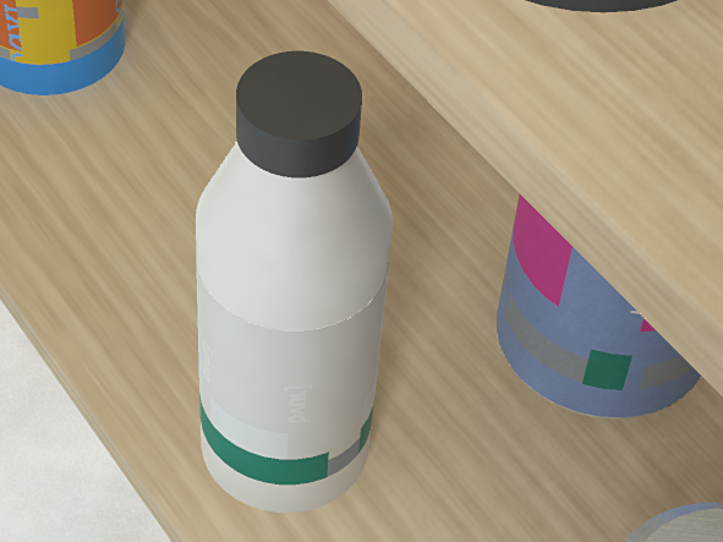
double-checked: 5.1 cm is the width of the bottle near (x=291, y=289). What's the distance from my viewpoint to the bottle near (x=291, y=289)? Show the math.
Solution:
Physical size ≈ 5.1 cm (given)
Endpoints: (197, 282), (385, 282)
Apparent size = 385 - 197 = 188 px
Focal length ≈ 1750 px
Depth = focal length * physical size / apparent size = 1750 * 5.1 / 188 = 47.5 cm
